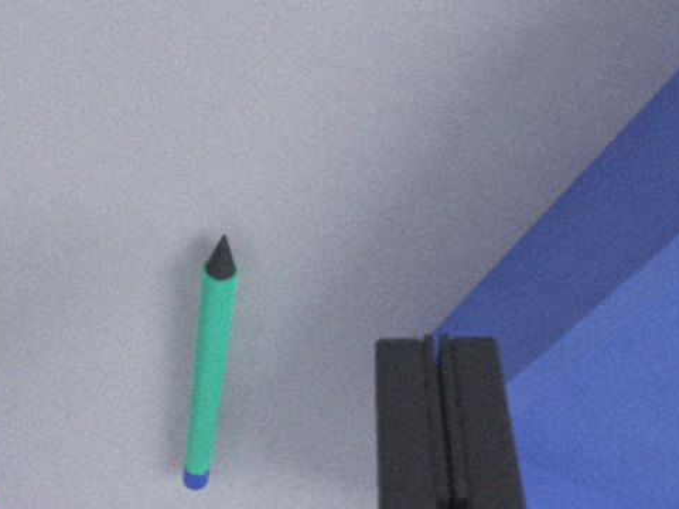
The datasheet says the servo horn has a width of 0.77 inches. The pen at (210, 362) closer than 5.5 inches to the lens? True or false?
false
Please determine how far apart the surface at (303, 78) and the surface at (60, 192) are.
2.8 inches
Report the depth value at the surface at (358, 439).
9.3 inches
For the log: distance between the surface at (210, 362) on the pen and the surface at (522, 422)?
3.6 inches
